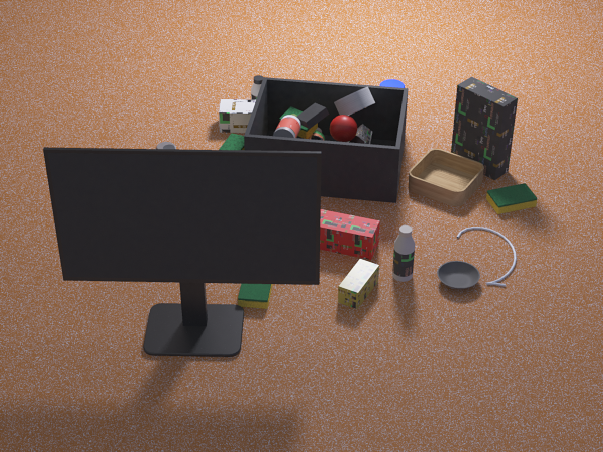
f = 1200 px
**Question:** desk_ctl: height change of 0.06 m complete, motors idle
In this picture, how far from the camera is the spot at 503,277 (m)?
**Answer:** 2.88

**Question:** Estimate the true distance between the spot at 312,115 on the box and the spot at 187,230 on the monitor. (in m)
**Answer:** 0.75

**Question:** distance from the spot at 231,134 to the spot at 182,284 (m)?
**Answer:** 0.76

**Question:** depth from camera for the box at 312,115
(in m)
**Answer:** 3.18

